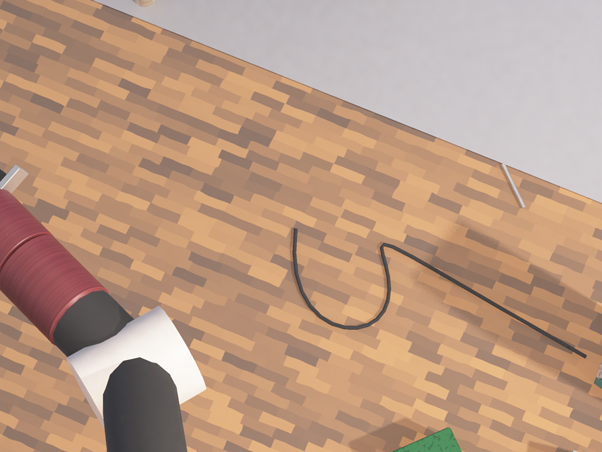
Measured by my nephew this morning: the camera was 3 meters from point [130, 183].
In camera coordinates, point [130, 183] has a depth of 3 meters.
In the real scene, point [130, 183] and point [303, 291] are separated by 0.27 meters, point to point.
